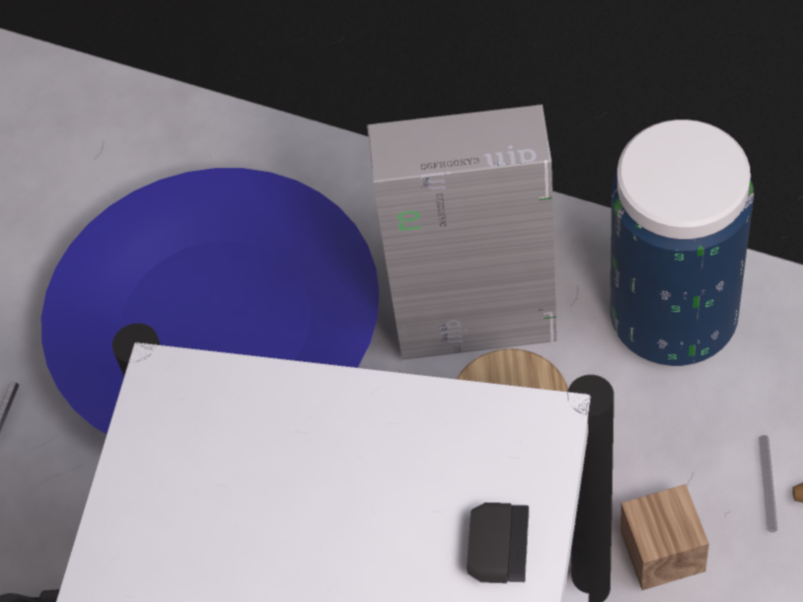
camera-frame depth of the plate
It's 1148 mm away.
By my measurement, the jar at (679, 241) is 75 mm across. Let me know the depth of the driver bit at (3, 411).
It's 1121 mm away.
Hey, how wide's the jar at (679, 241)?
75 mm
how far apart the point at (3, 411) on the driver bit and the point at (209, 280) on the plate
Straight line: 145 mm.
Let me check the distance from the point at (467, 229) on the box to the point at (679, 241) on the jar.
It comes to 115 mm.
